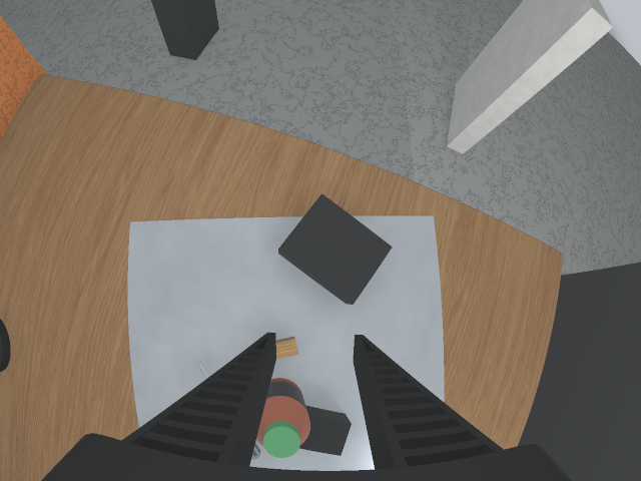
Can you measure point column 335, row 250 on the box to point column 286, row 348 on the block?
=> 11.8cm
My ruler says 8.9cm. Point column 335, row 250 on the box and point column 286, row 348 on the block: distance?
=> 8.9cm
